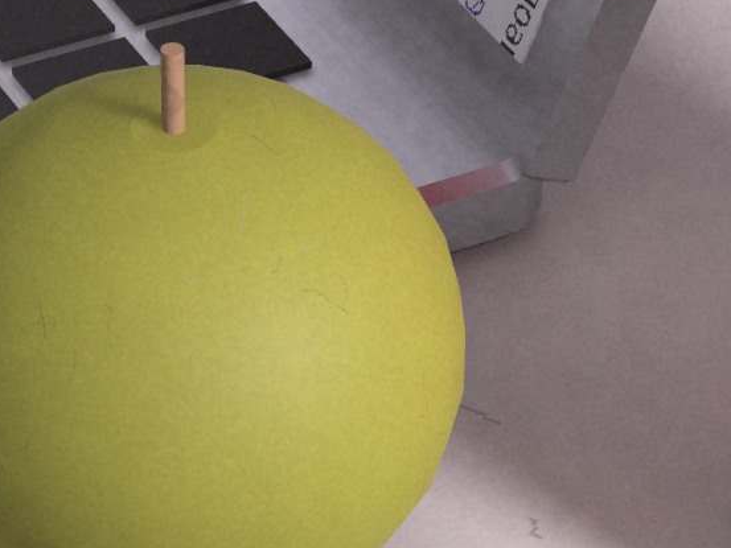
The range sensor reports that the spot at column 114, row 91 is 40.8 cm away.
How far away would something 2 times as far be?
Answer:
81.6 cm
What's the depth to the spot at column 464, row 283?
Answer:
about 46.8 cm
